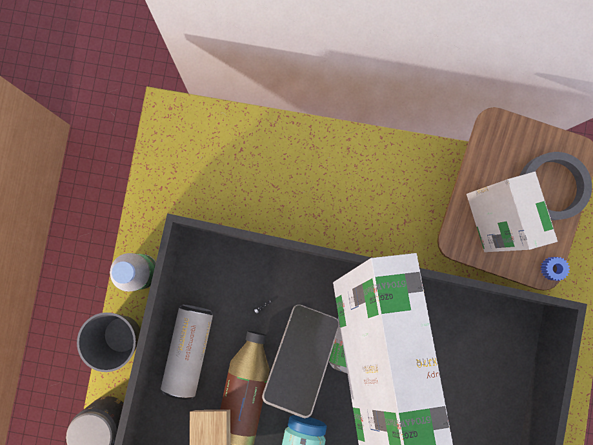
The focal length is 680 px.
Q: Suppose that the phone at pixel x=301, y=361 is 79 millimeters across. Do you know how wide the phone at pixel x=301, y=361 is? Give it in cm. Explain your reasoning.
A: True size ≈ 7.9 cm (given)
No estimate is needed, so the answer is 7.9 cm.
